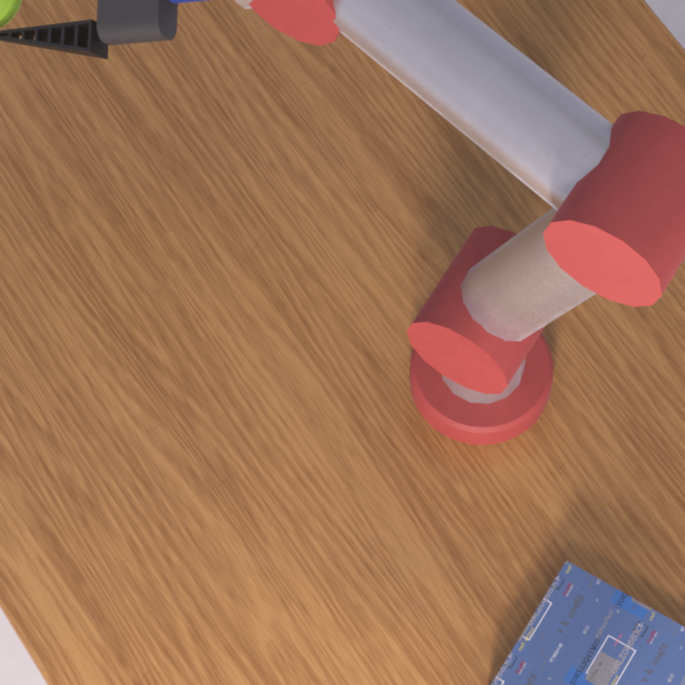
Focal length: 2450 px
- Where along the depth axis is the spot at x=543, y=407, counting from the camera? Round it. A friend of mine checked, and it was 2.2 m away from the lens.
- 2.2 m, going by the figure you gave.
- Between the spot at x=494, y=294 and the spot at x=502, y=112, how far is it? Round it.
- Straight line: 0.2 m.
